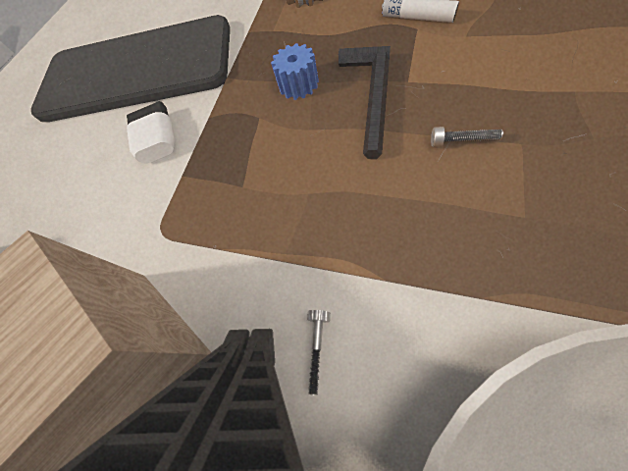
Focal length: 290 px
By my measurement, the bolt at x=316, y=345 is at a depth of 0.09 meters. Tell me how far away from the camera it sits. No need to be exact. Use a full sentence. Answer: In camera coordinates, the bolt at x=316, y=345 has a depth of 0.09 meters.
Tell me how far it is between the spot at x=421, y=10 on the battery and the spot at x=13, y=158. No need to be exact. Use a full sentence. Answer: The segment joining the spot at x=421, y=10 on the battery and the spot at x=13, y=158 has a length of 0.22 meters.
